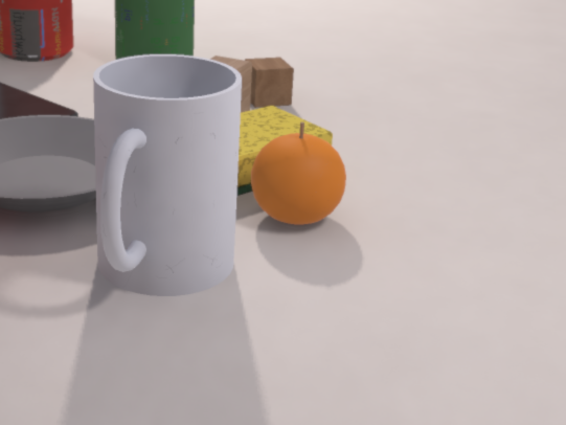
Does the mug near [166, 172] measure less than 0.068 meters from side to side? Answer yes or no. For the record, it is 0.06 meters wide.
yes
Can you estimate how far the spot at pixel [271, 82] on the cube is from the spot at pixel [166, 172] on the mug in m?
~0.255 meters
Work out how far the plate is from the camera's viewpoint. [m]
~0.516 meters
